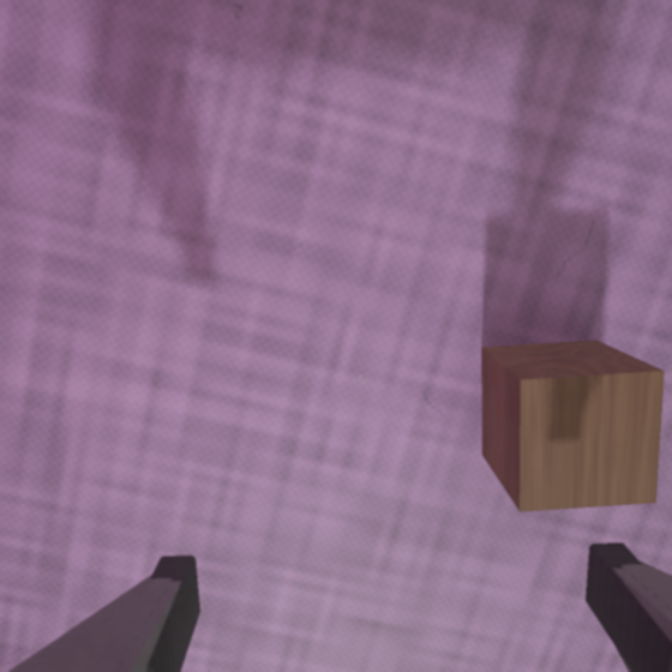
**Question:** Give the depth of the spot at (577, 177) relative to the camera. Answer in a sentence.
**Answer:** Measured from the camera, the spot at (577, 177) is 14.7 cm away.

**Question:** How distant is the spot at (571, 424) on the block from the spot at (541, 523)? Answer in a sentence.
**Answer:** A straight line from the spot at (571, 424) on the block to the spot at (541, 523) would be 5.4 cm long.

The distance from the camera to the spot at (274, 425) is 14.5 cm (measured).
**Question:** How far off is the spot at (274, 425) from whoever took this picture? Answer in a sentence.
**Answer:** The depth of the spot at (274, 425) is 14.5 cm.

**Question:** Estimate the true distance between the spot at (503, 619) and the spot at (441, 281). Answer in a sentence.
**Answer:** As the crow flies, the spot at (503, 619) to the spot at (441, 281) is 9.7 cm.

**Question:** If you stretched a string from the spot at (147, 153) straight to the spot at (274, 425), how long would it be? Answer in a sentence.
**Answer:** A string stretched from the spot at (147, 153) to the spot at (274, 425) would measure 7.2 cm.

